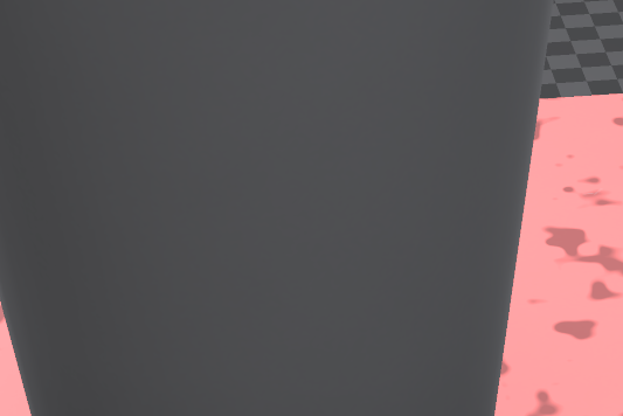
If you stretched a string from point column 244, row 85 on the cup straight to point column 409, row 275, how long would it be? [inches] around 1.3 in
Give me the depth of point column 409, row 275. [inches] around 9.4 in
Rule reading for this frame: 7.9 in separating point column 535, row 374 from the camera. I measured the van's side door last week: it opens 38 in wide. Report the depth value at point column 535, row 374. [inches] 7.9 in
